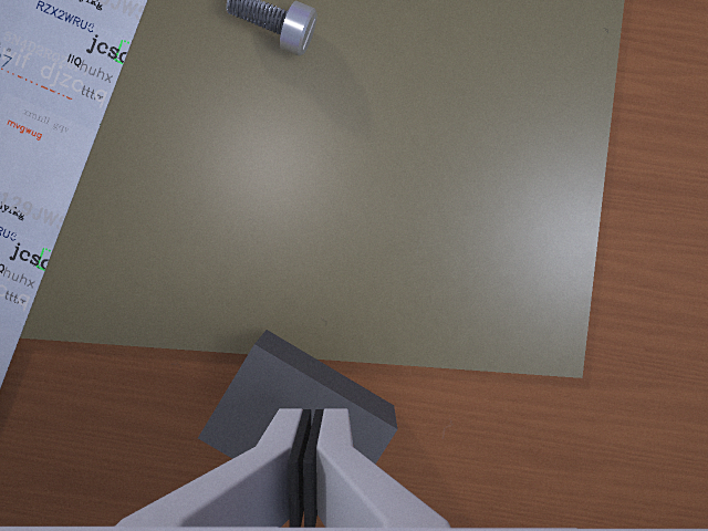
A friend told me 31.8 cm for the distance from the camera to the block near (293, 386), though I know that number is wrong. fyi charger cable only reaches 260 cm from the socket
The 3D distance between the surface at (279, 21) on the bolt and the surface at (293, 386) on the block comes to 11.5 cm.
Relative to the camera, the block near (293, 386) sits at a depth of 17.9 cm.
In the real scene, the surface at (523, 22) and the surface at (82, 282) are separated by 17.4 cm, point to point.
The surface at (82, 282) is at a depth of 19.9 cm.
